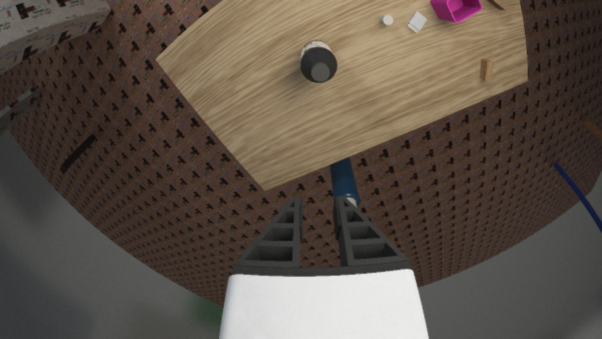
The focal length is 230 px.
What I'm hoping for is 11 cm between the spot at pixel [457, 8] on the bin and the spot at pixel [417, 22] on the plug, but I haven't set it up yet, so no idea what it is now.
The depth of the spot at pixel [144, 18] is 99 cm.
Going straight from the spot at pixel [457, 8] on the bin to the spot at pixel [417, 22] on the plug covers 13 cm.
